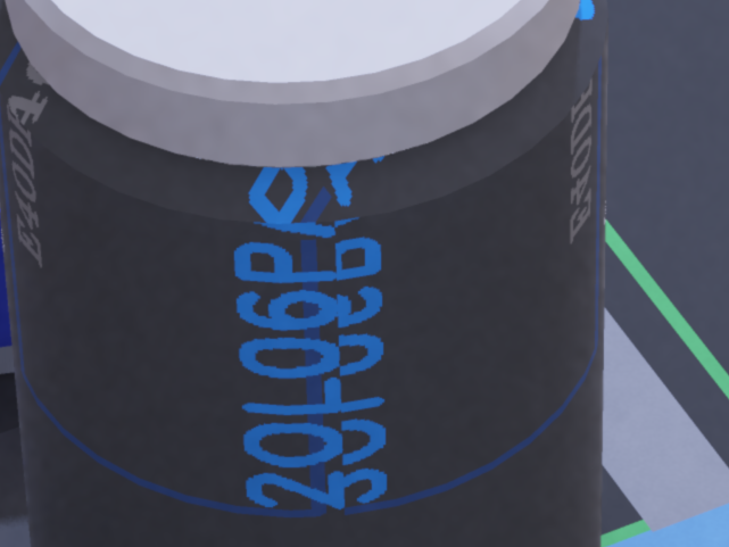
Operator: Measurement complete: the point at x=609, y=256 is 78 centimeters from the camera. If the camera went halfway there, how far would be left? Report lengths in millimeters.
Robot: That comes to 390 mm.
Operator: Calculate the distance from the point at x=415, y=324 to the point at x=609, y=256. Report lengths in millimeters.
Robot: Straight line: 147 mm.
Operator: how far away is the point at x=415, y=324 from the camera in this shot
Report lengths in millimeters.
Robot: 636 mm.
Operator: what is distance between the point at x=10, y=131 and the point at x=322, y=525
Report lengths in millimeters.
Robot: I get 63 mm.
